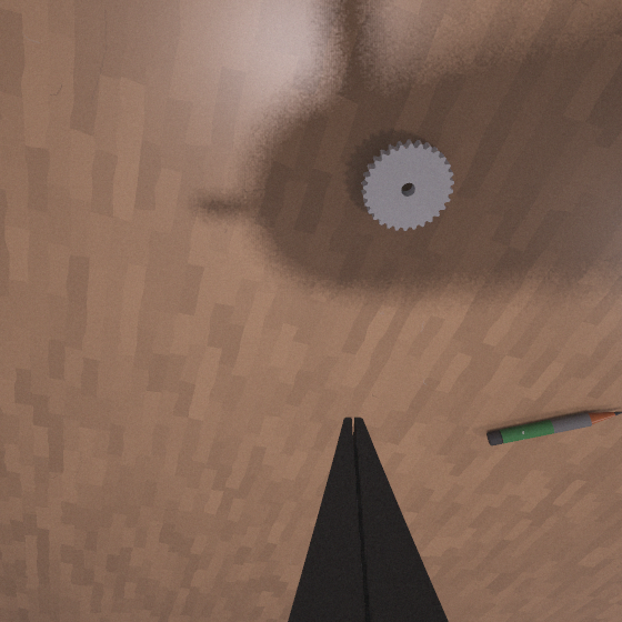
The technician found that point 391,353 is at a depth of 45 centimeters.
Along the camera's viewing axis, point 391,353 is 45 centimeters out.
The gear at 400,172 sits 34 centimeters from the camera.
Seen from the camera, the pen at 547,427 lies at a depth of 50 centimeters.
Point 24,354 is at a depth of 44 centimeters.
